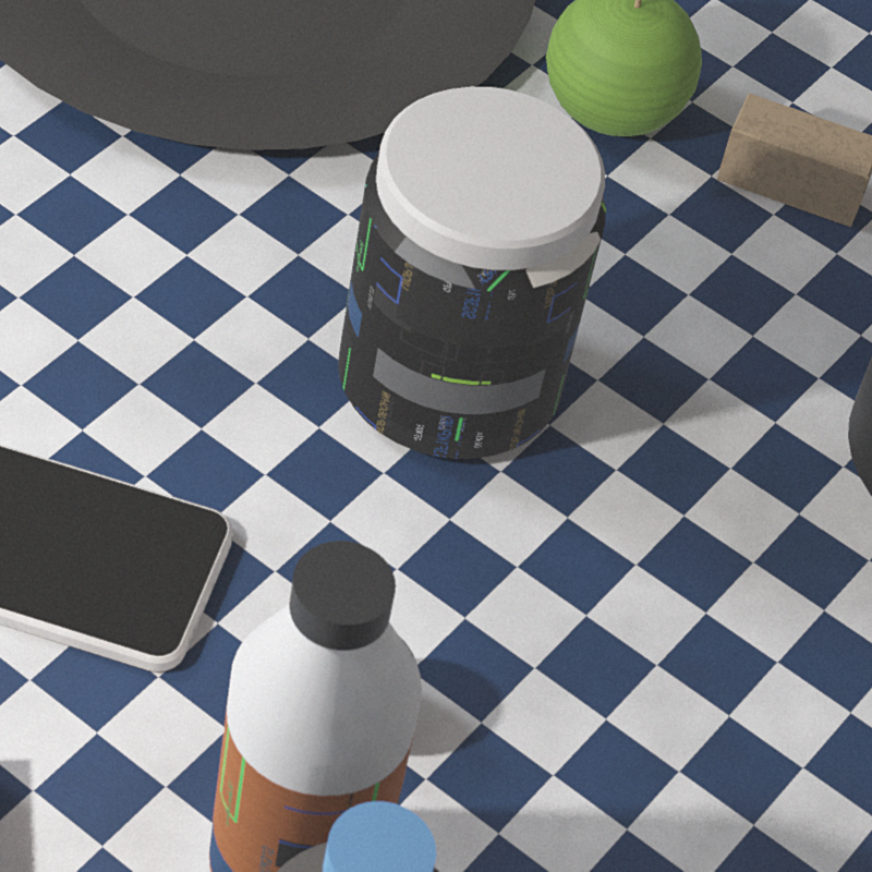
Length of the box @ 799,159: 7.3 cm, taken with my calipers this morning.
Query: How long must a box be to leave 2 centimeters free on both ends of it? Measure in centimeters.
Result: It works out to 11.3 centimeters.
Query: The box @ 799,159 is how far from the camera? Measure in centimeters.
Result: It's 134.9 centimeters away.
